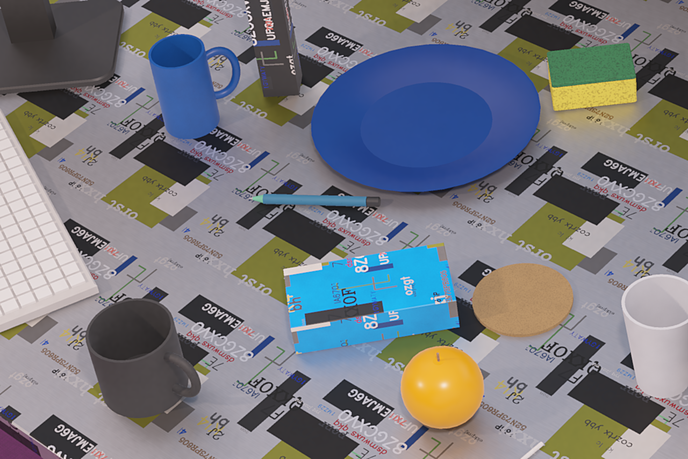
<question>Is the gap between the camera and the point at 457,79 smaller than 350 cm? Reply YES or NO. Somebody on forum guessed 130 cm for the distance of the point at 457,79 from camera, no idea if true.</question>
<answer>YES</answer>
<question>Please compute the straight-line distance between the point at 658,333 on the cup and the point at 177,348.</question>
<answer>Around 48 cm, point to point.</answer>
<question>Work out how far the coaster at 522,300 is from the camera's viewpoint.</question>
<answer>206 cm.</answer>
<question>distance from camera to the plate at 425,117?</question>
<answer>230 cm or so.</answer>
